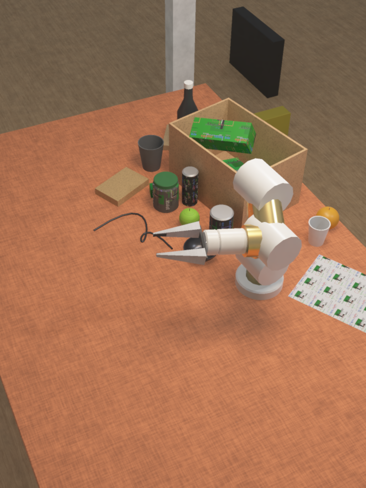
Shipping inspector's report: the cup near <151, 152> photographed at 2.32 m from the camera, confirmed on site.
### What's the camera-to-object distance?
2.32 m.

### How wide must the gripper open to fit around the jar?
0.08 m.

